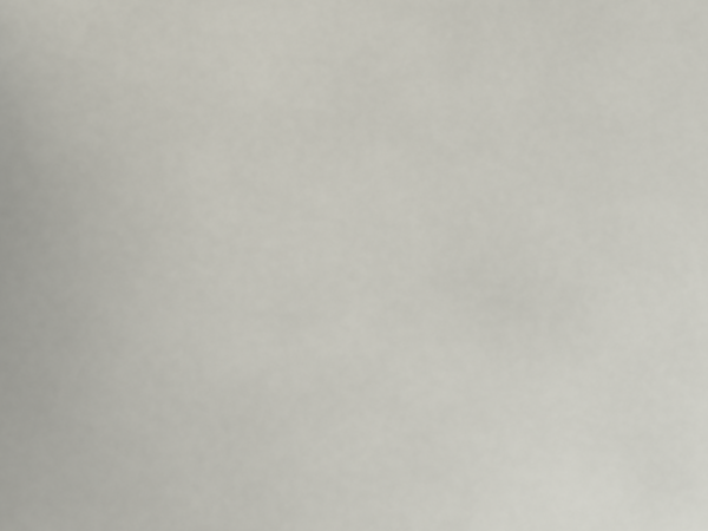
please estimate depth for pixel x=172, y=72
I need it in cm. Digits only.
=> 37
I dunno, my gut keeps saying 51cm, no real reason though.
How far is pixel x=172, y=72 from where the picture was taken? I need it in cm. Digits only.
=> 37
